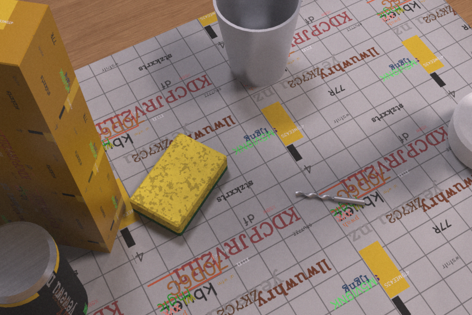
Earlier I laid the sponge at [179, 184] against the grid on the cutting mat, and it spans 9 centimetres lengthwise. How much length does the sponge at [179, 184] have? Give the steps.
Real size = 9.0 cm (your figure)
There's nothing to calculate: the length is 9.0 cm.
